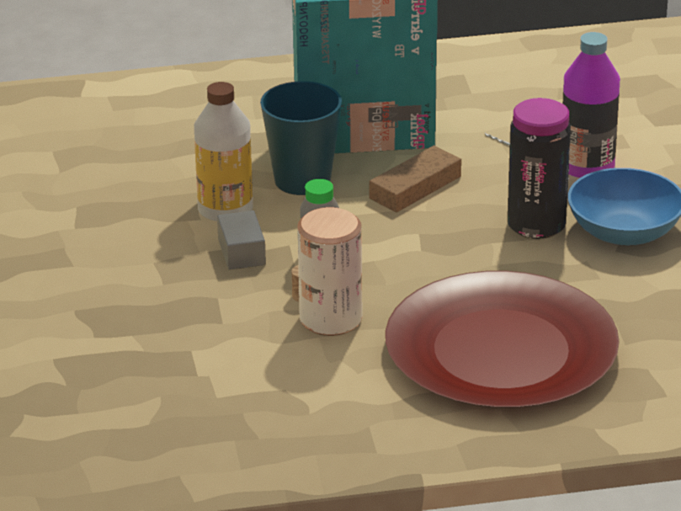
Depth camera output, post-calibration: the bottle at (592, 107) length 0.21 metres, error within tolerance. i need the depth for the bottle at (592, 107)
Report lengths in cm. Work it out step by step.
Actual size = 21.0 cm (from the question)
Edge pixels: (587, 173), (594, 32)
Size in pixels = sqrt((594 - 587)^2 + (173 - 32)^2) = 141 px
Focal length: about 2440 px
Depth = focal length * actual size / size in pixels = 2440 * 21.0 / 141 = 363.4 cm
